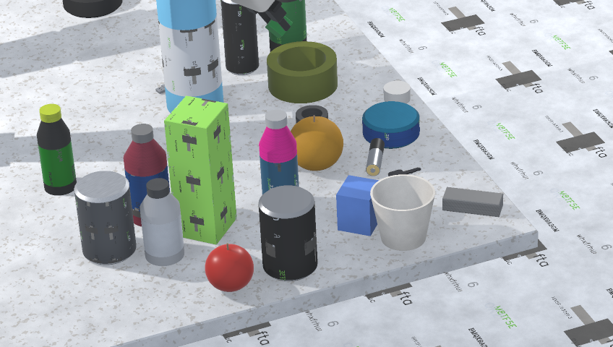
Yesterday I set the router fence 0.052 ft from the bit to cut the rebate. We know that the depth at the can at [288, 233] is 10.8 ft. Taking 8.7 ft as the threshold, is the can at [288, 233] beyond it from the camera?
yes

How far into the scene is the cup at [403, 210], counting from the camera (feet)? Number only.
11

